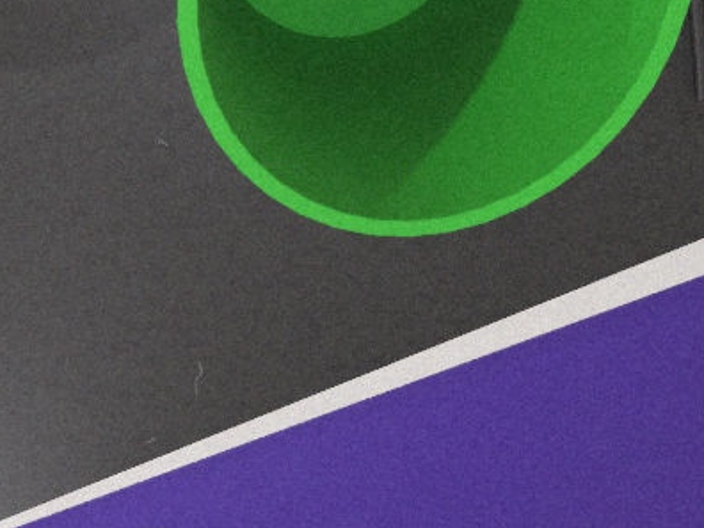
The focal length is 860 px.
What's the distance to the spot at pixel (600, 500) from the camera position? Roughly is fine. 53 inches.
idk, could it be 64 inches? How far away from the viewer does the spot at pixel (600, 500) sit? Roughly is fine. 53 inches.
